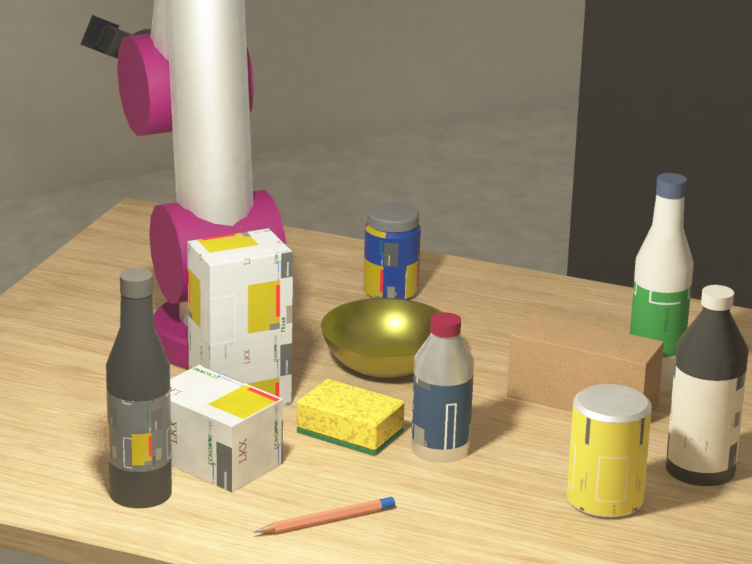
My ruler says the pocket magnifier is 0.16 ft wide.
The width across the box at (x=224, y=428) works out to 0.4 ft.
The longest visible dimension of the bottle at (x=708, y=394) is 0.7 ft.
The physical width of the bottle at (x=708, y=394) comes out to 0.2 ft.
